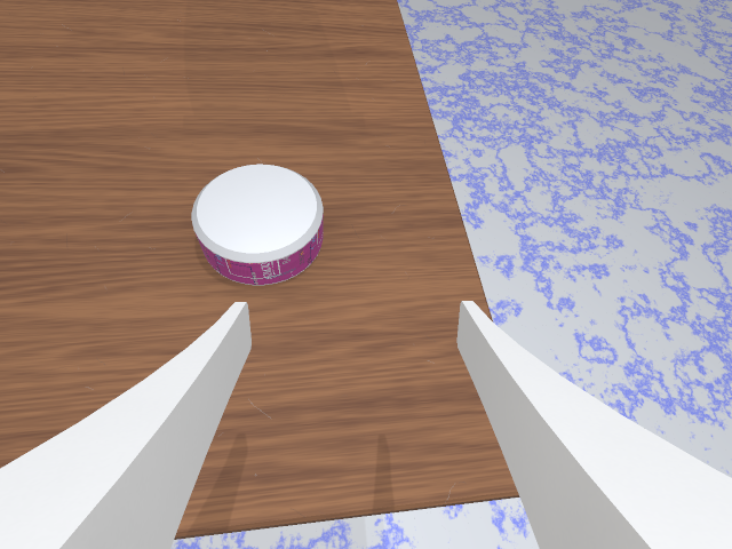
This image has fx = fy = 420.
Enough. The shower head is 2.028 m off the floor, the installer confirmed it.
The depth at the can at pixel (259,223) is 0.267 m.
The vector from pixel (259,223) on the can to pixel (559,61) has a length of 2.455 m.
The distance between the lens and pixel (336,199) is 0.331 m.
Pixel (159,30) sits 0.436 m from the camera.
